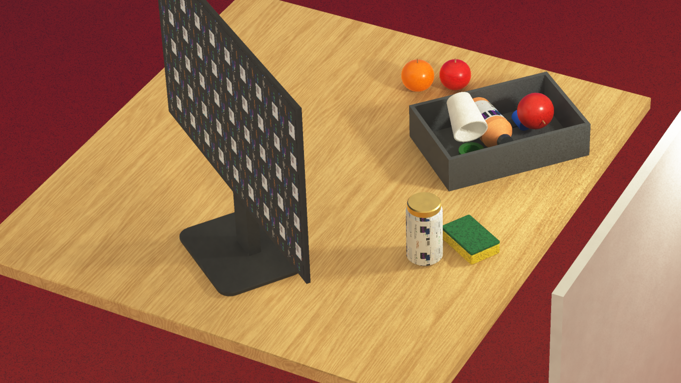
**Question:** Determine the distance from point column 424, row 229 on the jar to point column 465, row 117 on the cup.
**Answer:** approximately 0.34 meters

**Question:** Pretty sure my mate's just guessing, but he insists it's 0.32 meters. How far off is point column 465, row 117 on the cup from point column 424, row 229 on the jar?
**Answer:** approximately 0.34 meters

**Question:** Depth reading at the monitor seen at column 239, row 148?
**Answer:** approximately 3.95 meters

